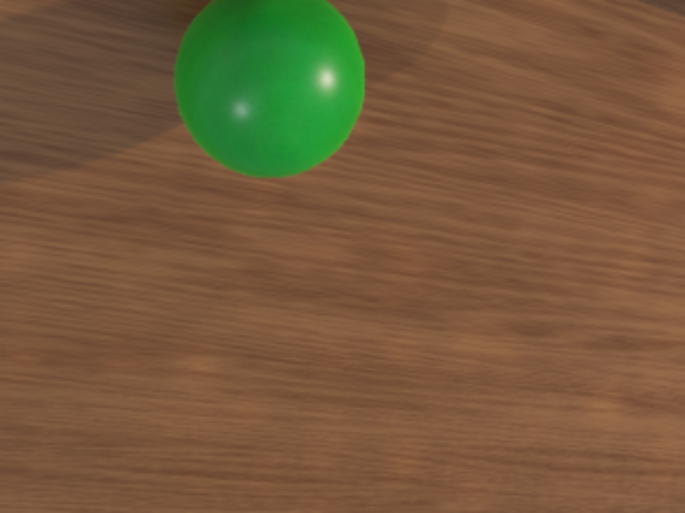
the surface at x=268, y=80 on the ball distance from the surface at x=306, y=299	11.9 centimeters
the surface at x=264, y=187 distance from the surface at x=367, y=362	9.3 centimeters
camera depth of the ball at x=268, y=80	20.1 centimeters
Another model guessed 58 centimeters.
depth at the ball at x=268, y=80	20.1 centimeters
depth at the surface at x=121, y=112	24.5 centimeters
